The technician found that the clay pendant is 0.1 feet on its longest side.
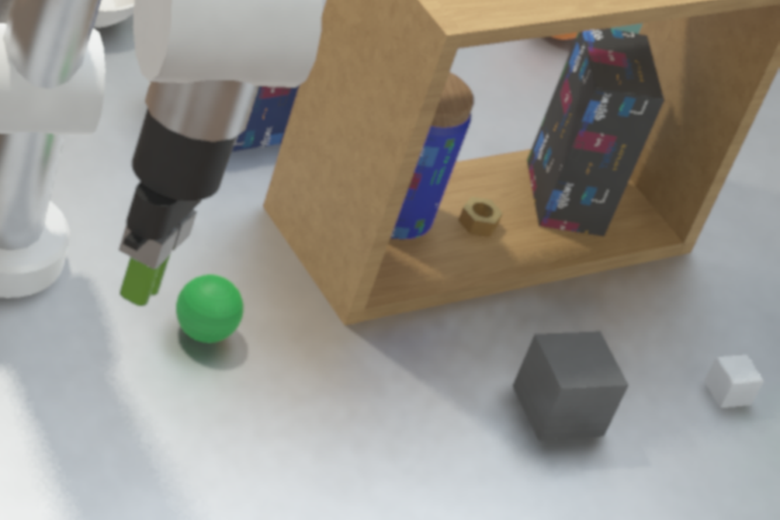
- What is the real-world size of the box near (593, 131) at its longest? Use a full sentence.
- The span of the box near (593, 131) along its longest direction is 0.6 feet.
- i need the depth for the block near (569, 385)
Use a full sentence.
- The depth of the block near (569, 385) is 5.9 feet.
